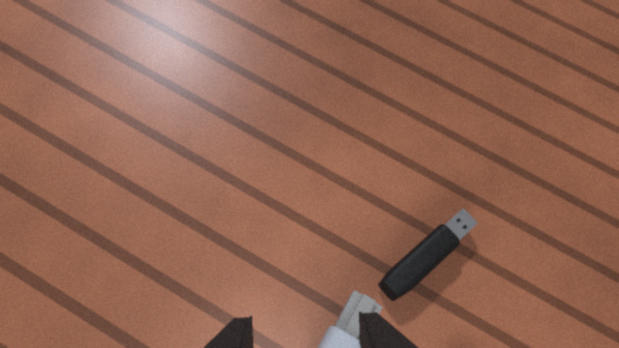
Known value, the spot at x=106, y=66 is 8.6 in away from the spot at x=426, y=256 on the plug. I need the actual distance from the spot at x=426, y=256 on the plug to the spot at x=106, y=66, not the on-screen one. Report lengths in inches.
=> 8.6 in, as you mentioned.
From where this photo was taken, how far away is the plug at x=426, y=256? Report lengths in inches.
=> 10.1 in.
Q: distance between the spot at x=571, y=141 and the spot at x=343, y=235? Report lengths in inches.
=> It comes to 6.5 in.
